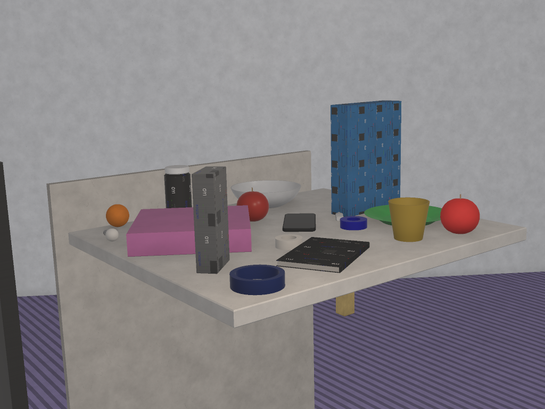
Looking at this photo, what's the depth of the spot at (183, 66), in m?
3.73m
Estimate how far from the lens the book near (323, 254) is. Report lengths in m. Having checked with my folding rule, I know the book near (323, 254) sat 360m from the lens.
360m can't be right. It looks like about 1.32m.
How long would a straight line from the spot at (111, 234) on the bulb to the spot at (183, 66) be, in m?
2.38m
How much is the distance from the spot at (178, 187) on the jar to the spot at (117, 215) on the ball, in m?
0.16m
